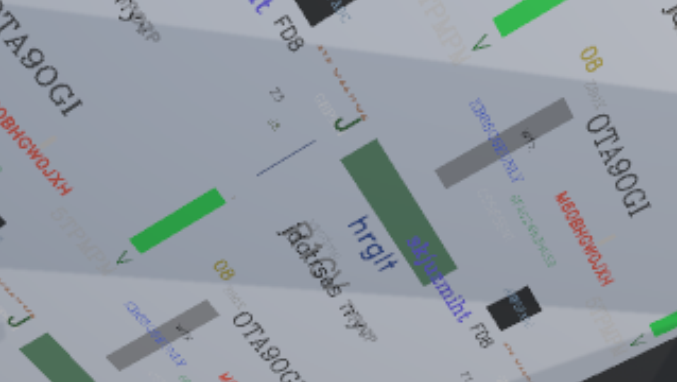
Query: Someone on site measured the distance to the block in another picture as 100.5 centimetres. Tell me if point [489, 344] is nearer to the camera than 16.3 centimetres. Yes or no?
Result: No
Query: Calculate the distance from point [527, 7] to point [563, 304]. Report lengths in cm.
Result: 9.3
